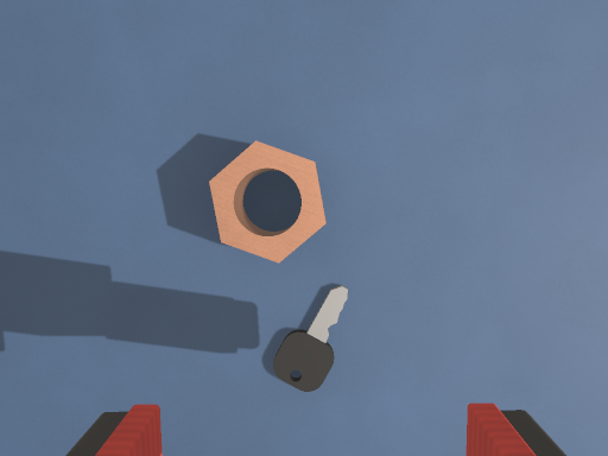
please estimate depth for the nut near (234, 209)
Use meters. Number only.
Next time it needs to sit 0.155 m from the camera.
0.142

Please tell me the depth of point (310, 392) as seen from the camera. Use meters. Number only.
0.163

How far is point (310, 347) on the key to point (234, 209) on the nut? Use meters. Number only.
0.053

